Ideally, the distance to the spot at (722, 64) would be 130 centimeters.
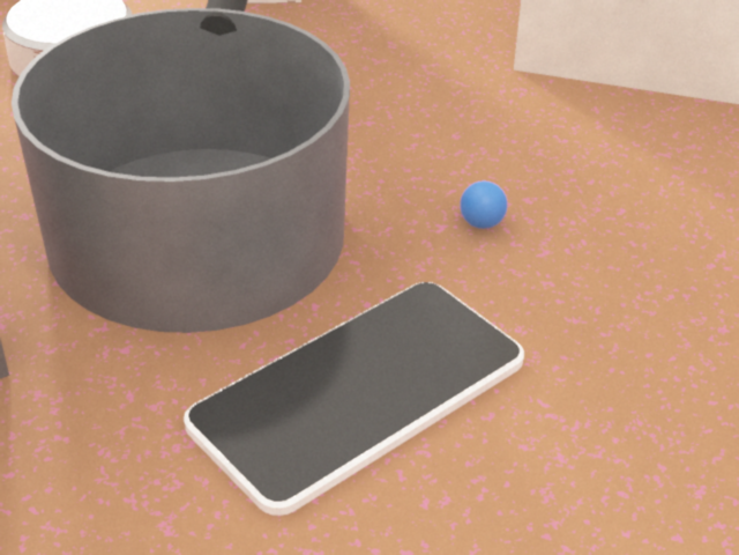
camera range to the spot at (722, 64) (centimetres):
77
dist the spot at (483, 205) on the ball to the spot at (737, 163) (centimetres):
18
